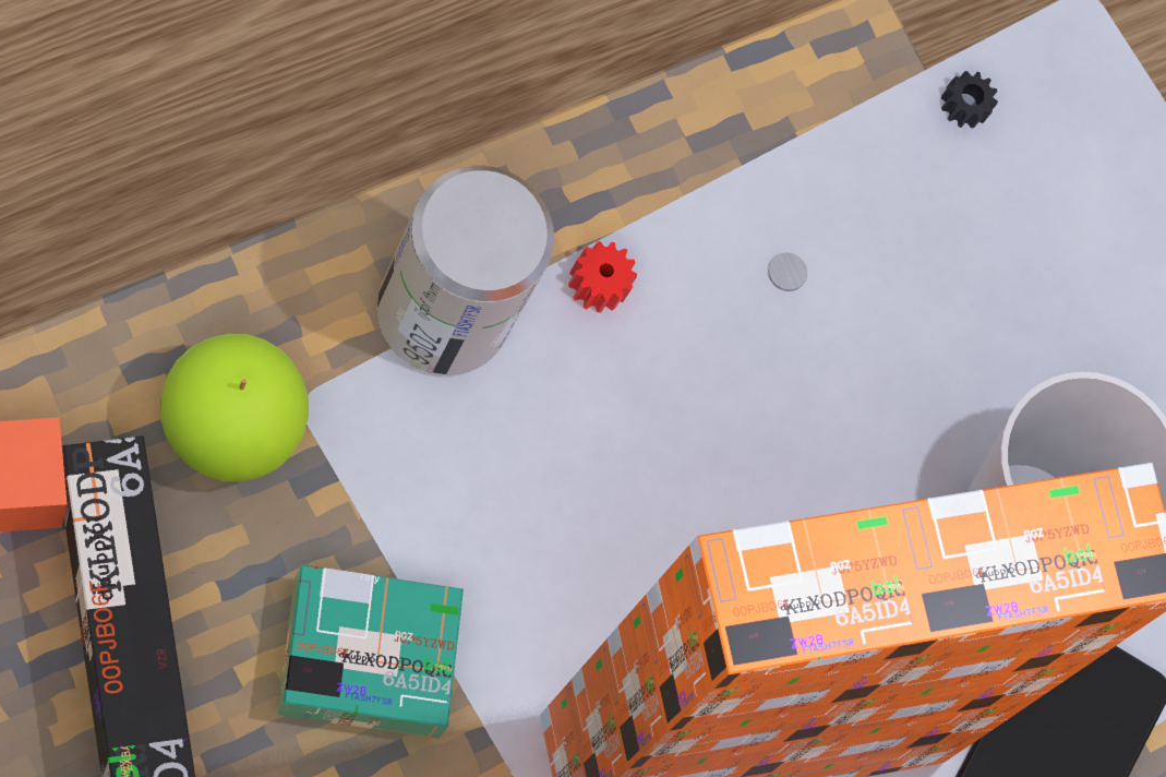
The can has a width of 0.06 m.
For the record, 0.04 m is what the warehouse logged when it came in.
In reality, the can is 0.04 m wide.
